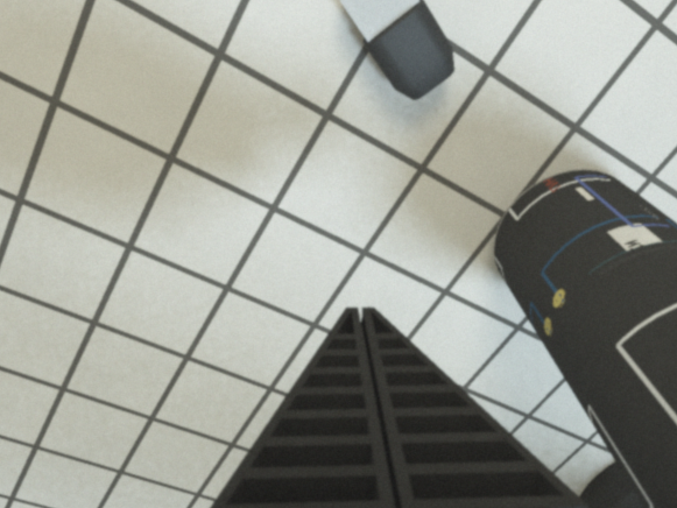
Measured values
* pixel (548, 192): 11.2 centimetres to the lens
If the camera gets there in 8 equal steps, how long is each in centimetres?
1.4 centimetres
